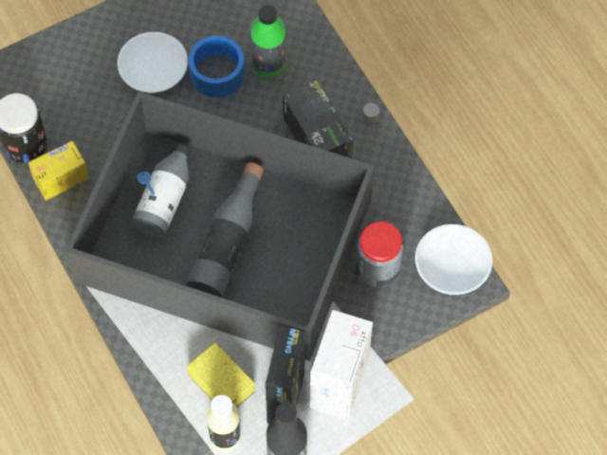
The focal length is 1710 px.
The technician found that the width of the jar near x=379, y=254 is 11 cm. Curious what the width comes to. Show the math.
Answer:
Physical span = 11.0 cm (given)
So the width is 11.0 cm.
